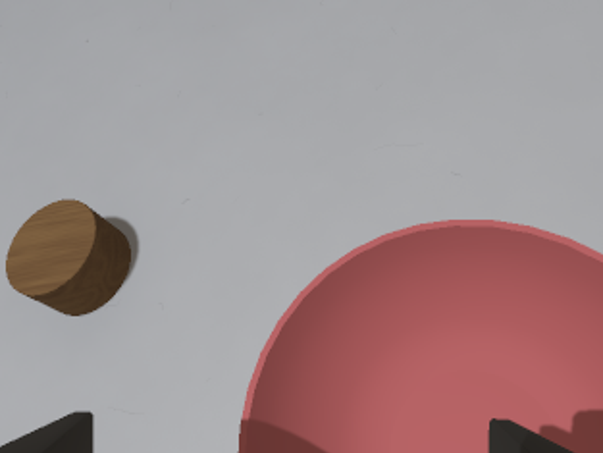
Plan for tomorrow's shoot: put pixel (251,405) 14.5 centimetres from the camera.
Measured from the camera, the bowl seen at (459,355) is 25.2 centimetres away.
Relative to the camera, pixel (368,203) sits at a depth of 30.6 centimetres.
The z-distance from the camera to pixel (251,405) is 22.2 centimetres.
